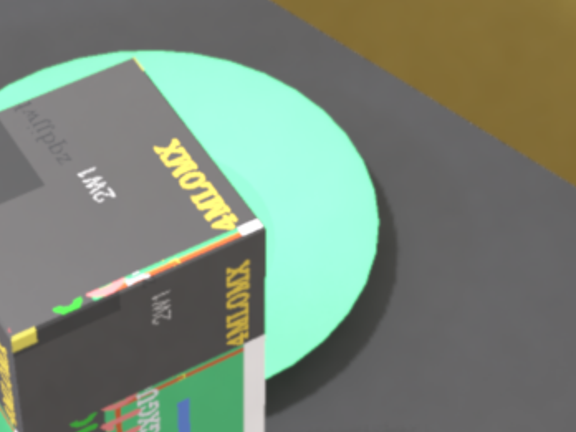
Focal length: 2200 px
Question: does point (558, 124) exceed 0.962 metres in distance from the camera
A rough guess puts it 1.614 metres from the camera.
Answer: Yes

